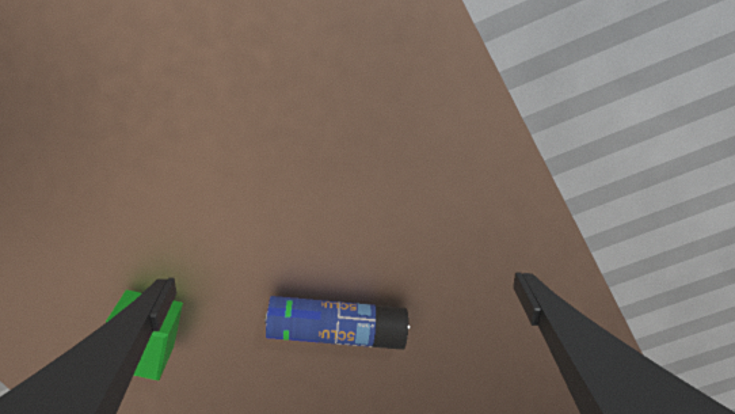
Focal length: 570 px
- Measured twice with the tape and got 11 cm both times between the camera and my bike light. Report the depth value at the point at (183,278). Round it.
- 29 cm
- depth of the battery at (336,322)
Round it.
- 28 cm
